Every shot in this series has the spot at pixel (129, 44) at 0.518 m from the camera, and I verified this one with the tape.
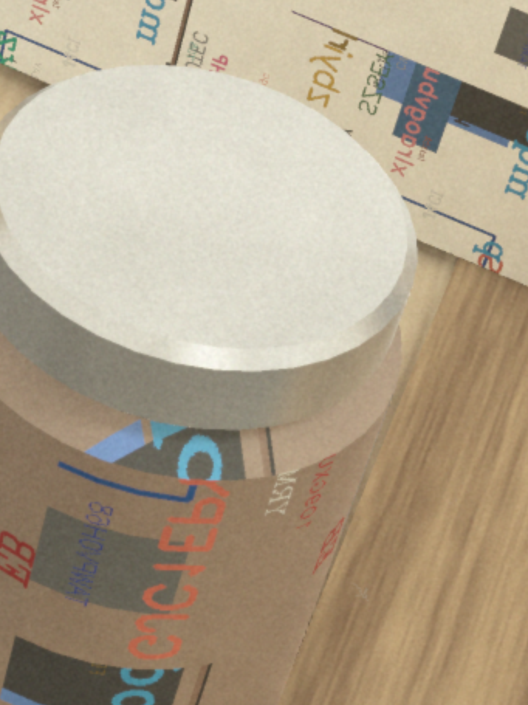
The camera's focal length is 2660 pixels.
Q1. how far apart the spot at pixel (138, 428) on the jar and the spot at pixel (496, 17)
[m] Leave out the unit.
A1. 0.163

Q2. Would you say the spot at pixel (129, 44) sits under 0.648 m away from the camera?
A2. yes

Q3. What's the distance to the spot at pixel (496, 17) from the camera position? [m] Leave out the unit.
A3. 0.486

